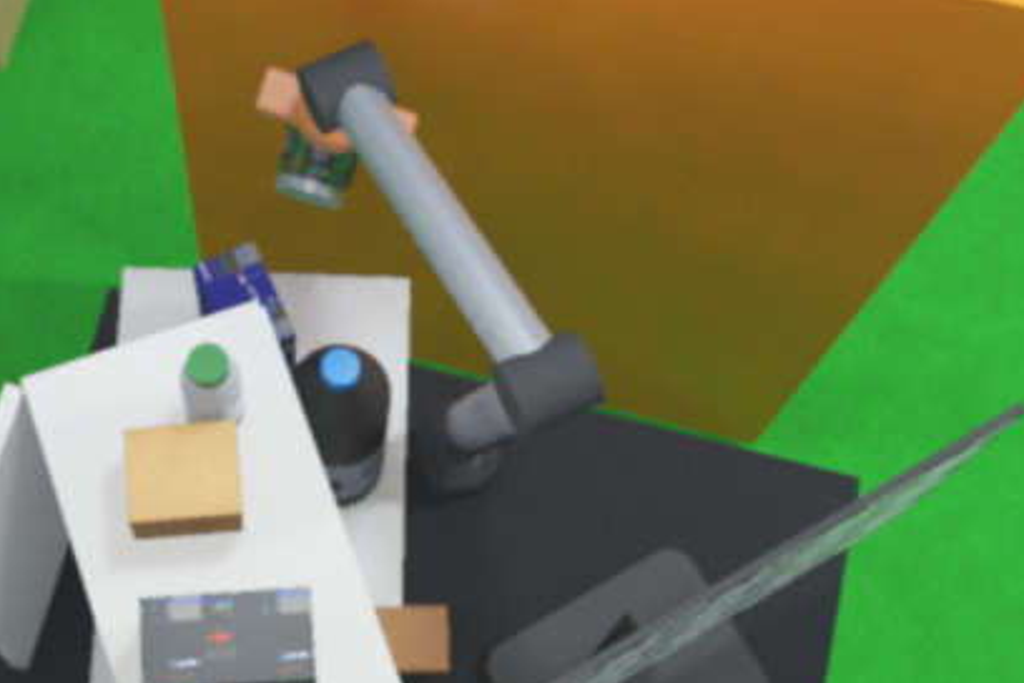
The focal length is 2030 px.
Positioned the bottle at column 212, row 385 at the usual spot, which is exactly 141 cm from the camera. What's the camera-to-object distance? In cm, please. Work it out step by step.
Distance from the camera ≈ 141.0 cm (from the question)
So the depth is 141.0 cm.
